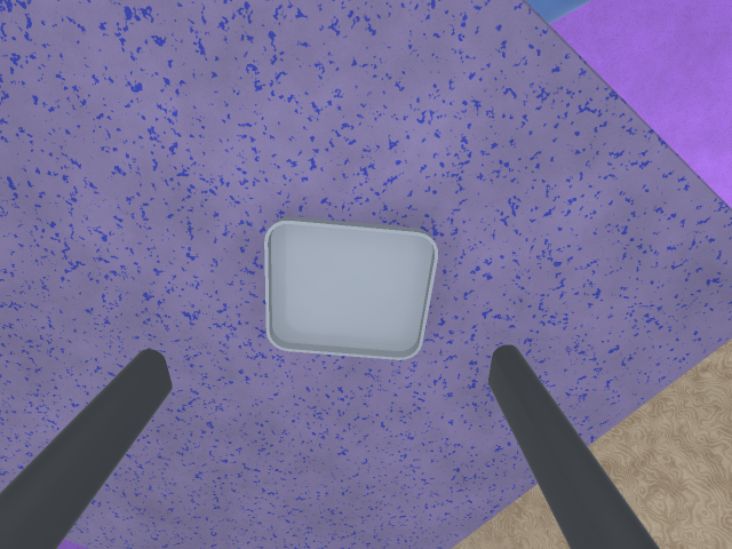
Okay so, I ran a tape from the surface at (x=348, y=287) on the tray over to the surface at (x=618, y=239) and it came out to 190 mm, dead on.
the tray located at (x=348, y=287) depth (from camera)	255 mm
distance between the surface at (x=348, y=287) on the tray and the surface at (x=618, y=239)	190 mm
